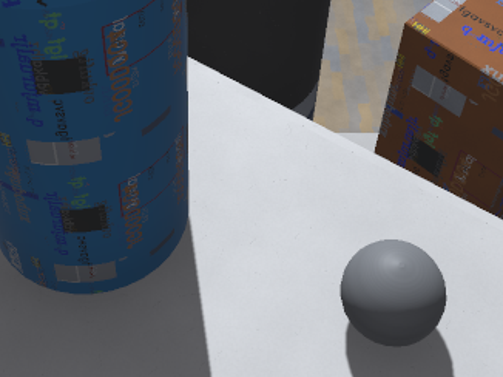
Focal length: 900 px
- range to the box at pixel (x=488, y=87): 16.4 in
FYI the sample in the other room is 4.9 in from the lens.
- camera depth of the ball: 9.5 in
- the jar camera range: 7.2 in
